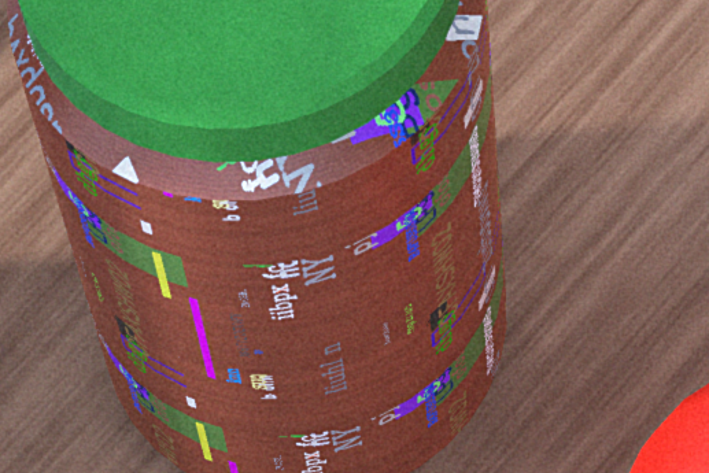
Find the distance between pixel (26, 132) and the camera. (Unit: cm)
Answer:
72 cm
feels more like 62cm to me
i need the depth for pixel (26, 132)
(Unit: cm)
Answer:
72 cm
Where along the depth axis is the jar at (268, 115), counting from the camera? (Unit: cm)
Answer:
54.7 cm
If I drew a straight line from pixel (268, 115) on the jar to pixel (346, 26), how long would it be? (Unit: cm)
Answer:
2 cm
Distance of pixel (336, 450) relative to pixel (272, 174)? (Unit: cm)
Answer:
10.4 cm
